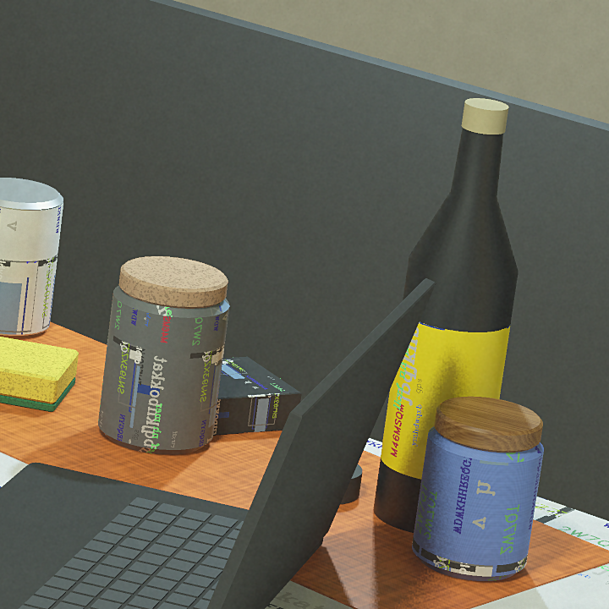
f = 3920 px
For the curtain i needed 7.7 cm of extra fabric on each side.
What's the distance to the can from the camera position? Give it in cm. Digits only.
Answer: 300
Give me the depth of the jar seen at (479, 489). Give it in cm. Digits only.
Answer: 262
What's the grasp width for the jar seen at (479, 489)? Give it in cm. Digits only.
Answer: 8
